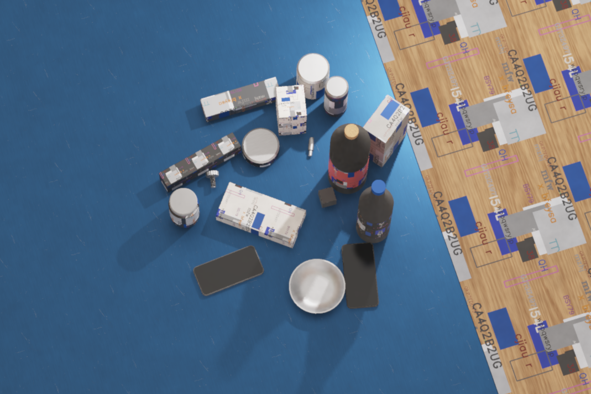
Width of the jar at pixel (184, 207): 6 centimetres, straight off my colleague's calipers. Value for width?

6 centimetres

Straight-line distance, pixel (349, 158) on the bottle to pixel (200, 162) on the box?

36 centimetres

